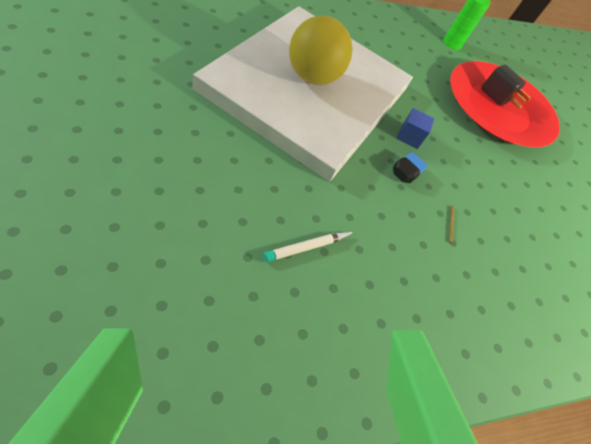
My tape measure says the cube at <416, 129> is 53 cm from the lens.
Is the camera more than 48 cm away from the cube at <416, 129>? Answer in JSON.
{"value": true}

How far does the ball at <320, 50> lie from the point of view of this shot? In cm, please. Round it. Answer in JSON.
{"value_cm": 47}

